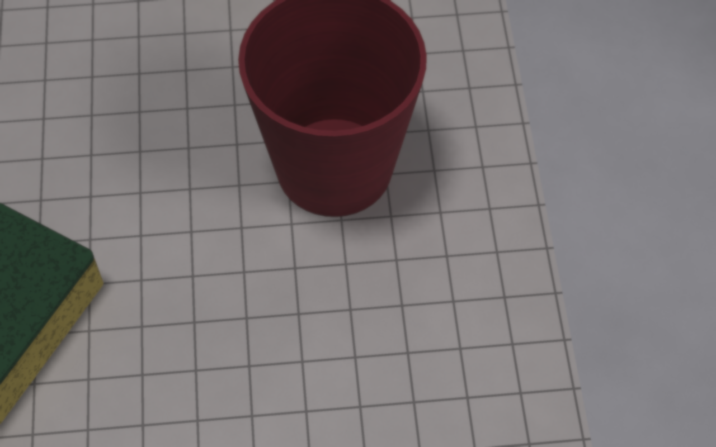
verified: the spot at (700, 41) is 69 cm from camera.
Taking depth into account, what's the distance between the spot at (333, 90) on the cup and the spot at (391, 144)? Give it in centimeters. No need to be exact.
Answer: 7 cm.
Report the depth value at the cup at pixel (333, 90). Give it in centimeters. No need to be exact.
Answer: 64 cm.
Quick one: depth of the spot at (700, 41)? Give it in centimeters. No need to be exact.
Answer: 69 cm.
